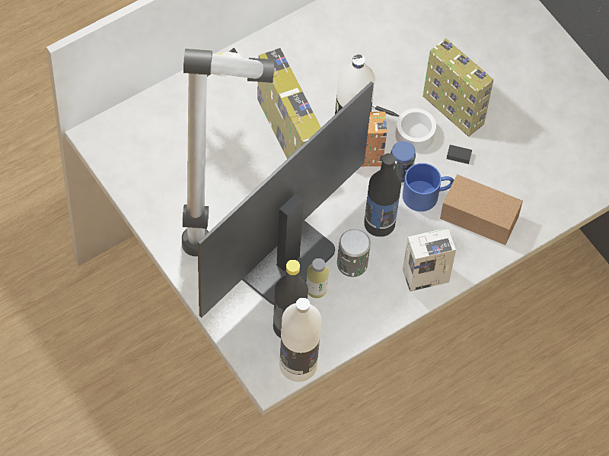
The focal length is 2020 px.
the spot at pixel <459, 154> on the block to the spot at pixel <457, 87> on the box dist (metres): 0.17
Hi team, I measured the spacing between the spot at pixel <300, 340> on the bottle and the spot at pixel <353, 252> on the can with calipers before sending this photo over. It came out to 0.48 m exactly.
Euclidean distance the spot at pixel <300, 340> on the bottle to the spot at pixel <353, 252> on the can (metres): 0.48
